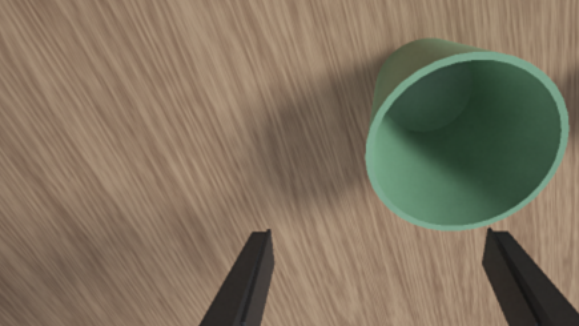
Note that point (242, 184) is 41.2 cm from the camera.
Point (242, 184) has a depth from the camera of 41.2 cm.
